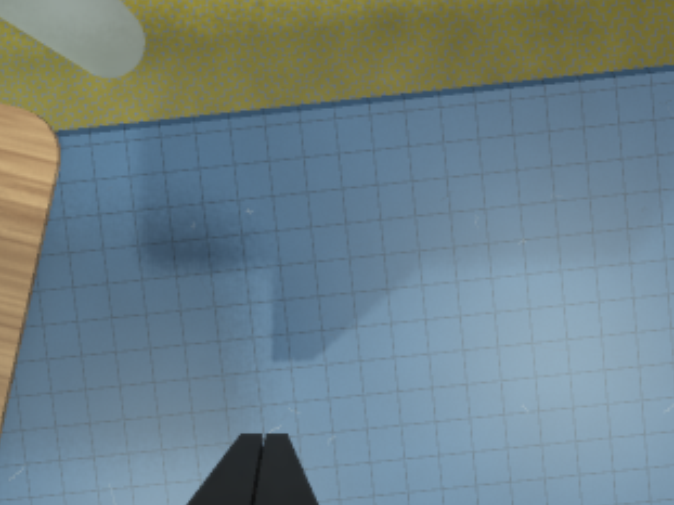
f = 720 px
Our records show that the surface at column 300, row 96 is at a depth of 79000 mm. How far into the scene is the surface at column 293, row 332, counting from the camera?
about 191 mm

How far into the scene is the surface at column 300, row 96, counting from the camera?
It looks closer to 895 mm, so I'd double-check that 79000 mm.

